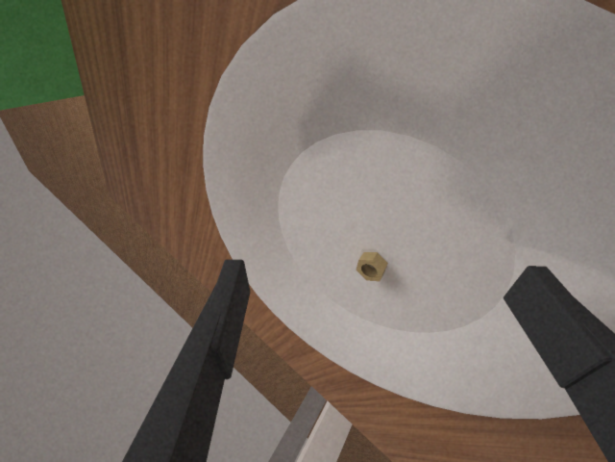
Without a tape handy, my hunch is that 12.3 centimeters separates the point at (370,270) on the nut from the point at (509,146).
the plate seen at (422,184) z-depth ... 12.6 centimeters.
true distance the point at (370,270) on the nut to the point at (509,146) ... 9.8 centimeters.
